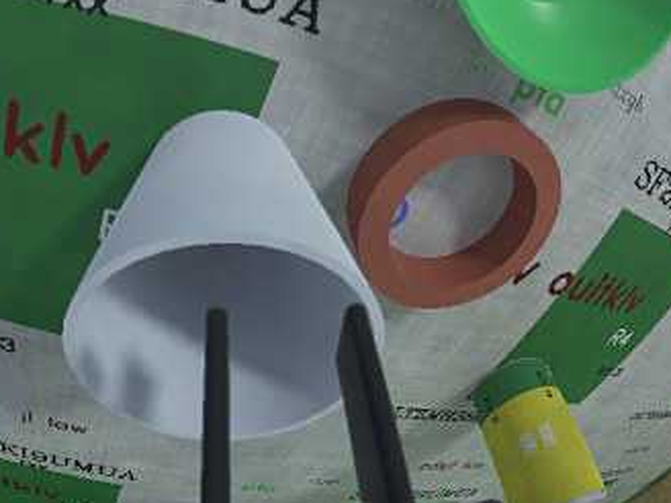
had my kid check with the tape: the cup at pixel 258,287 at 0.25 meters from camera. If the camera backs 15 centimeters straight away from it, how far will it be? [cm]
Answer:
40
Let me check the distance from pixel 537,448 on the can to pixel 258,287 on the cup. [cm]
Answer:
27.8
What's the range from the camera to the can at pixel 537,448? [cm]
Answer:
36.3
